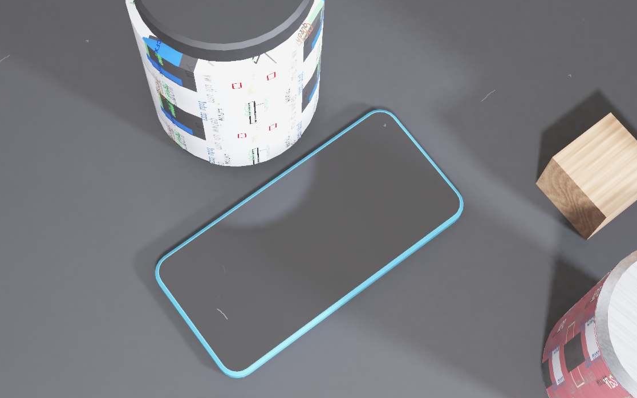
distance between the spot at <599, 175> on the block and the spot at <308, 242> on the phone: 15cm
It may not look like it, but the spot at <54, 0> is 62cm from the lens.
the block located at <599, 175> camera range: 55cm
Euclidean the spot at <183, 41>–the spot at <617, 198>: 23cm
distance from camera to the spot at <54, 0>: 62cm
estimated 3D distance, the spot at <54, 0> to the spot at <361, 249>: 22cm
